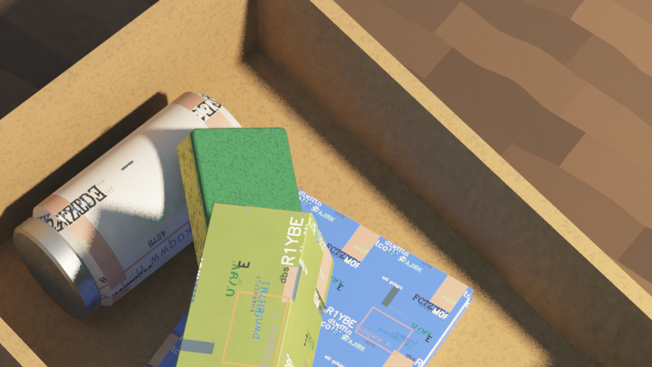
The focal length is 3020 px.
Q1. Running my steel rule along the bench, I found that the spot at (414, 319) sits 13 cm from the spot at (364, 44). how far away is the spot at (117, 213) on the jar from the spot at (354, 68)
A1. 13 cm

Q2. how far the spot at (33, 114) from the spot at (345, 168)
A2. 17 cm

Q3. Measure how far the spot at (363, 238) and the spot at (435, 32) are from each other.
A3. 13 cm

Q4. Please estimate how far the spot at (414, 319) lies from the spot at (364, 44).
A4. 13 cm

